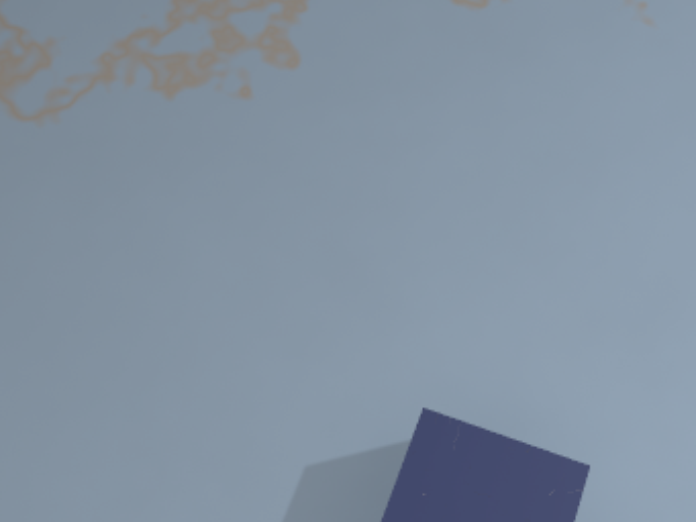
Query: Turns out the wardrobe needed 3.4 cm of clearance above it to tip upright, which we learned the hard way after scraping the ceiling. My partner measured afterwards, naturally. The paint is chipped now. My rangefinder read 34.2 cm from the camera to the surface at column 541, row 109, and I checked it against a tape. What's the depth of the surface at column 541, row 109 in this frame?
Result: 34.2 cm.
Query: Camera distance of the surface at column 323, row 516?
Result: 28.1 cm.
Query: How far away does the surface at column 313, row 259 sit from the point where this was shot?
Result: 32.1 cm.
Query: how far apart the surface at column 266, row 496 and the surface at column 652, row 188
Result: 19.2 cm.
